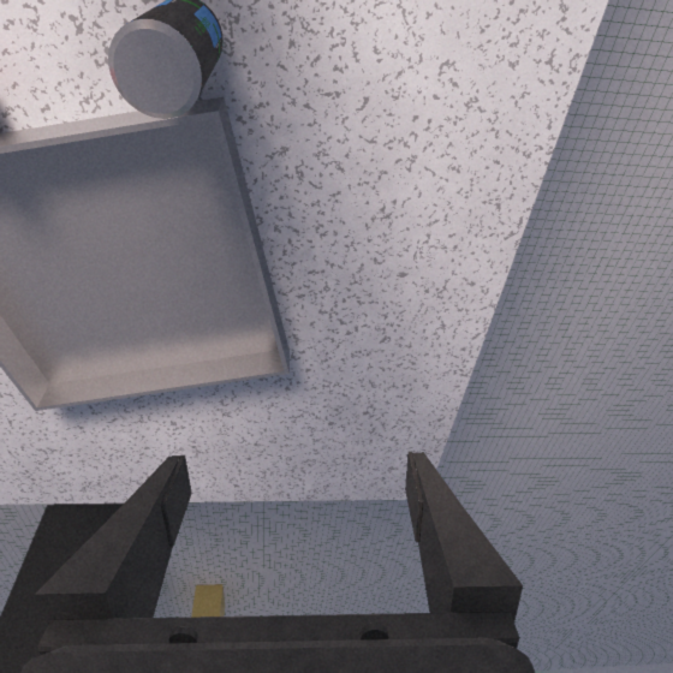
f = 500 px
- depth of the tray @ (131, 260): 512 millimetres.
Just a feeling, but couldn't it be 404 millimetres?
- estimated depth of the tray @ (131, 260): 512 millimetres.
